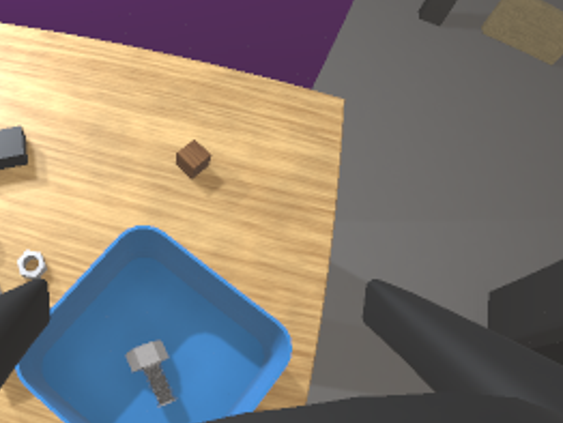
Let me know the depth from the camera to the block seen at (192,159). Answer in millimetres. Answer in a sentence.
In camera coordinates, the block seen at (192,159) has a depth of 479mm.
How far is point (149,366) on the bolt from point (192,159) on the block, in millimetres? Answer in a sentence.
The straight-line distance between point (149,366) on the bolt and point (192,159) on the block is 213mm.
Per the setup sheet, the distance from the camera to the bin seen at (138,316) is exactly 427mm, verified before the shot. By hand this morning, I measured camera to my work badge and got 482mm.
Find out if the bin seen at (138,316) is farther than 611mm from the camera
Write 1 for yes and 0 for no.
0
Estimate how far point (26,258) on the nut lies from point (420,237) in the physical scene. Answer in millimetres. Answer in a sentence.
Between point (26,258) on the nut and point (420,237), the distance is 1482mm.
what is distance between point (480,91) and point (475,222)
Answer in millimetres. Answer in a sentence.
Between point (480,91) and point (475,222), the distance is 701mm.
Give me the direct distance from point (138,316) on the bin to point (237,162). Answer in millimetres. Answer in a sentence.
A straight line from point (138,316) on the bin to point (237,162) would be 202mm long.
